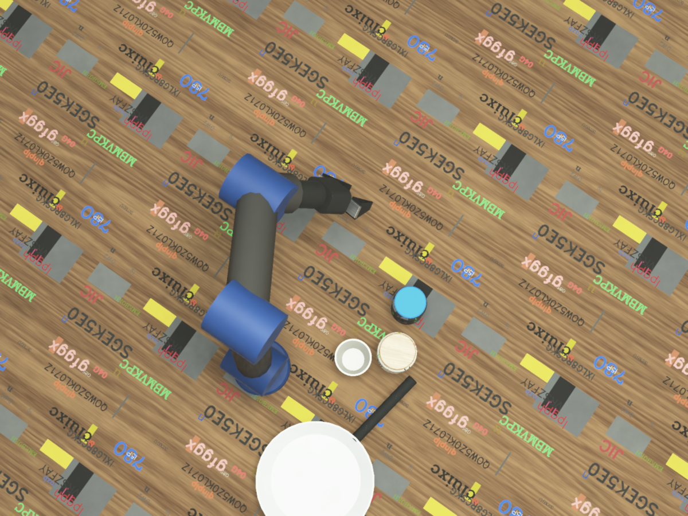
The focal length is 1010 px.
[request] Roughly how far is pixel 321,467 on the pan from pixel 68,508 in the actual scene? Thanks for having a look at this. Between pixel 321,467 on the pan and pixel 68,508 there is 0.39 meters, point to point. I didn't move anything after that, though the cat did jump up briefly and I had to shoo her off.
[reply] 0.39 meters
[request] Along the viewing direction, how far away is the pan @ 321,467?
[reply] about 1.54 meters
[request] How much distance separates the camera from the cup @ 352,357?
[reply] about 1.57 meters
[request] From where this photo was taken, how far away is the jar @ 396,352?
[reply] about 1.49 meters
